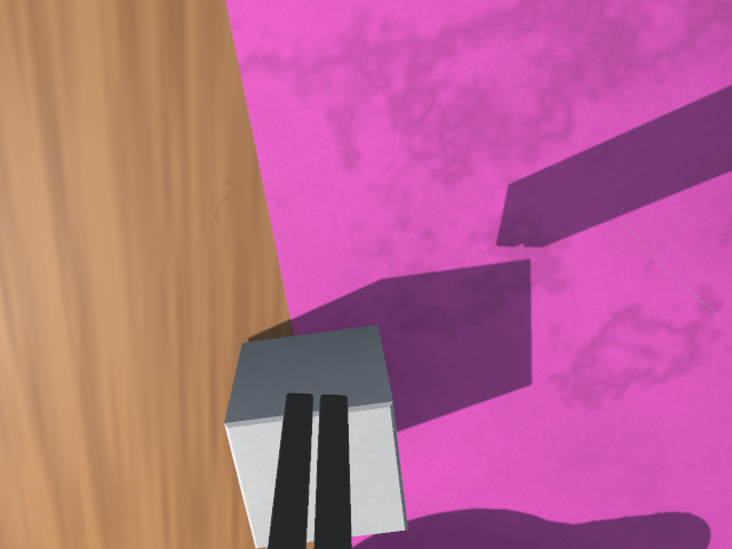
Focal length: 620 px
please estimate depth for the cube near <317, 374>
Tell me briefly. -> The camera depth at the cube near <317, 374> is 11.8 cm.
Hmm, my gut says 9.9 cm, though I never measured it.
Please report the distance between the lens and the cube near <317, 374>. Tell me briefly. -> The cube near <317, 374> sits 11.8 cm from the camera.
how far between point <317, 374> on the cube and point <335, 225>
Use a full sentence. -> The distance from point <317, 374> on the cube to point <335, 225> is 3 cm.
